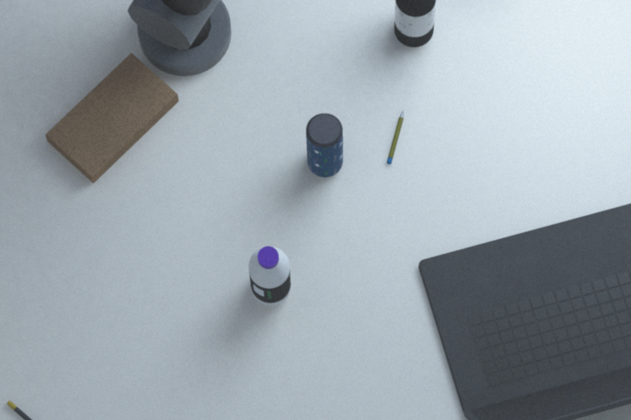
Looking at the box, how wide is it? about 0.1 m
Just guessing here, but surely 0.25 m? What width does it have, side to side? about 0.1 m
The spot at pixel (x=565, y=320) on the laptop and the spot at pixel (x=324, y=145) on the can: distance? about 0.43 m
